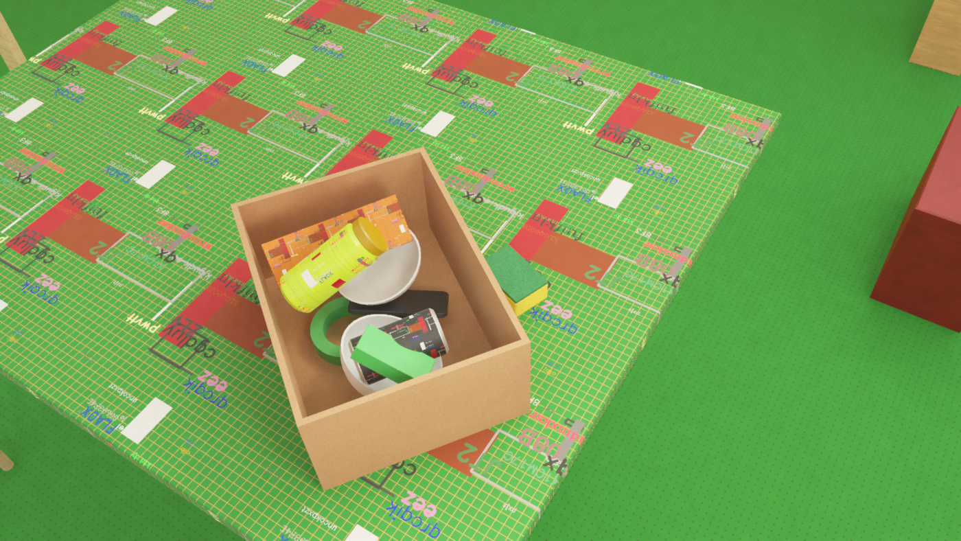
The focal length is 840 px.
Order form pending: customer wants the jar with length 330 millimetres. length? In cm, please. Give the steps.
Distance ≈ 112.4 cm
Opposite edges: (287, 301), (378, 230)
Apparent size = √((378 − 287)² + (301 − 230)²) = 115 px
Real size = distance × apparent size / focal length = 112.4 × 115 / 840 = 15.4 cm
